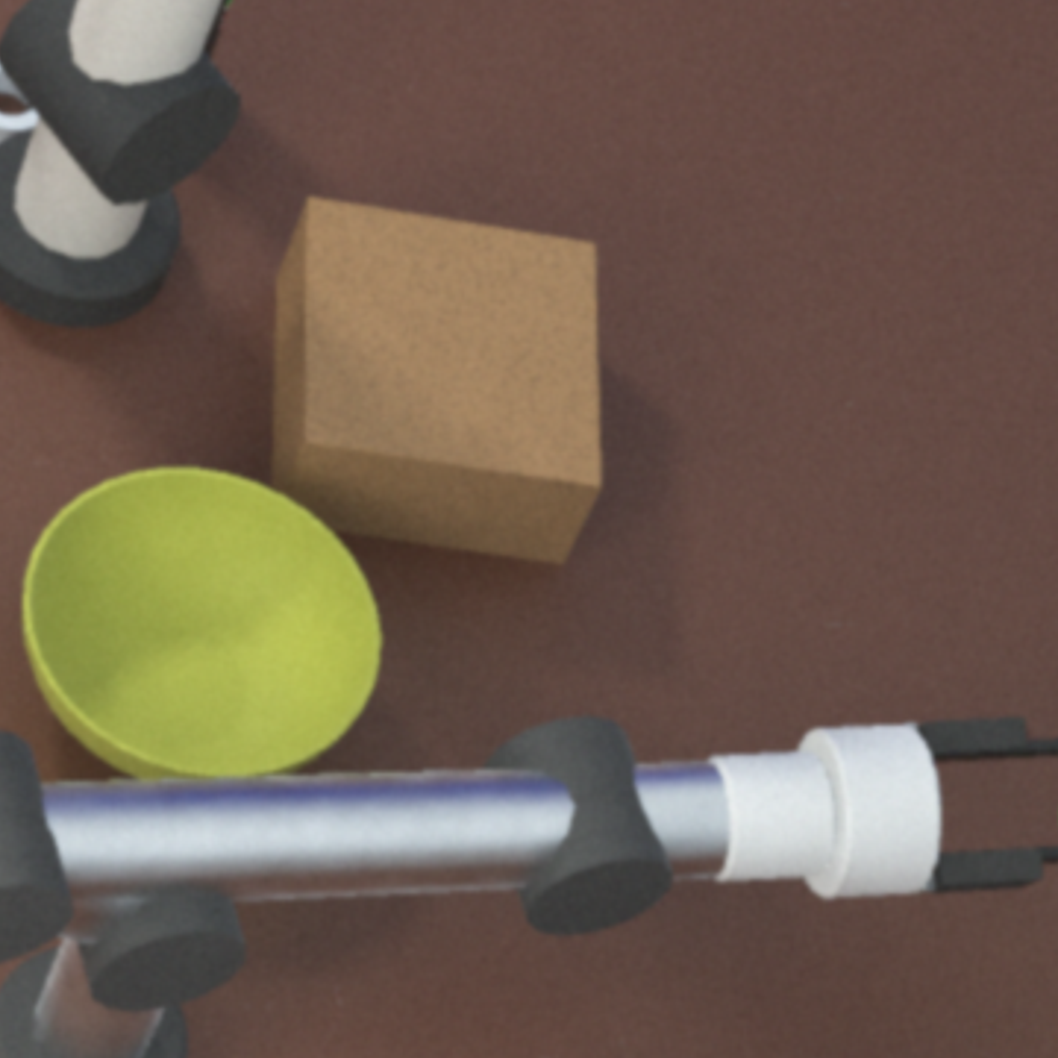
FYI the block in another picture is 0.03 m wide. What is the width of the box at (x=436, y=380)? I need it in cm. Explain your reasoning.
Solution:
Distance from the camera ≈ 272.1 cm
Edges: (277, 357), (597, 404)
Apparent span = sqrt((597 - 277)^2 + (404 - 357)^2) = 323 px
Focal length ≈ 5080 px
Real span = distance from the camera * apparent span / focal length = 272.1 * 323 / 5080 = 17.3 cm
